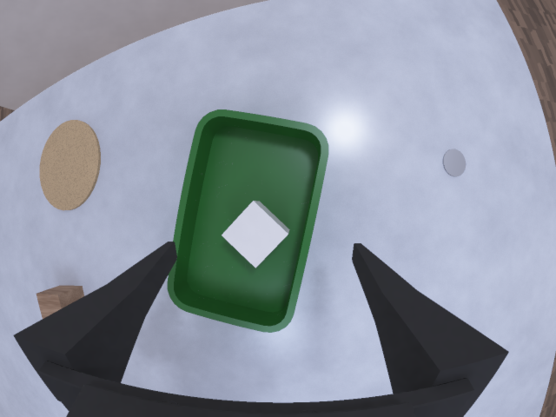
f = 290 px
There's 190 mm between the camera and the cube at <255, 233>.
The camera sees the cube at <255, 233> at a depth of 190 mm.
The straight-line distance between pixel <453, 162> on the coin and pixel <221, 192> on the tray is 197 mm.
